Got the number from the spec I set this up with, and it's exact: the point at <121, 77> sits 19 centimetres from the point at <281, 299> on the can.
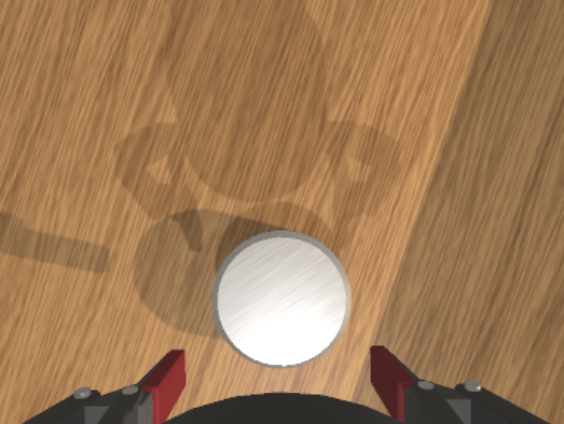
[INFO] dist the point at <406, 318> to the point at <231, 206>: 15 centimetres
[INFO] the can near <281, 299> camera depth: 19.3 centimetres
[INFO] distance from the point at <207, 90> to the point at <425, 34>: 16 centimetres
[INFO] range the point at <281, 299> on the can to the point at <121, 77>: 19 centimetres
